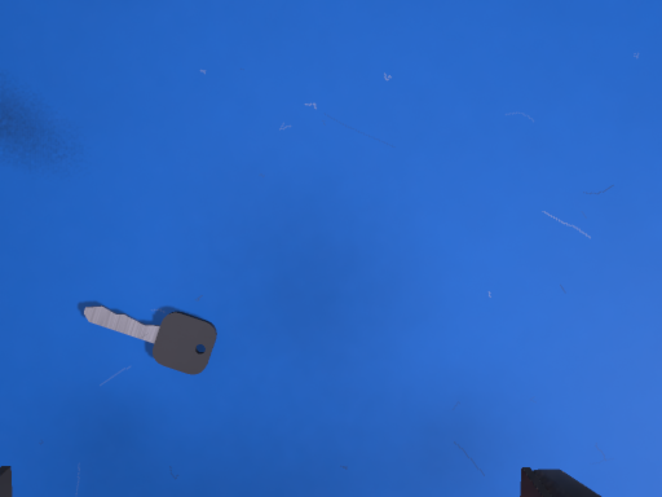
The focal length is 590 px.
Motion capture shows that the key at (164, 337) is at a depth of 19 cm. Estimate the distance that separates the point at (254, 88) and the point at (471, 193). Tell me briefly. Straight line: 7.7 cm.
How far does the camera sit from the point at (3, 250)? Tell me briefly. The depth is 18.9 cm.
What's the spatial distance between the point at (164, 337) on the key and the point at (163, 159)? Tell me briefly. It comes to 5.7 cm.
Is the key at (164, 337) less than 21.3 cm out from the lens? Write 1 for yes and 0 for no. 1
